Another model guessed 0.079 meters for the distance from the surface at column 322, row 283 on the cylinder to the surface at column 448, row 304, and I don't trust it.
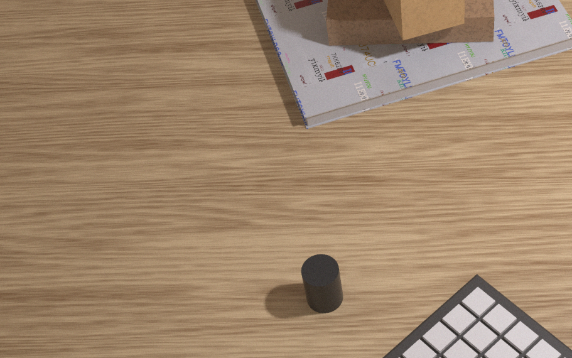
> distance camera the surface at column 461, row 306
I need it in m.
Roughly 0.743 meters.
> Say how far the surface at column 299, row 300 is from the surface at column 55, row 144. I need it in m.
Roughly 0.259 meters.
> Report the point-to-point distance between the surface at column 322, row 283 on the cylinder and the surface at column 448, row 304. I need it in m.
Roughly 0.088 meters.
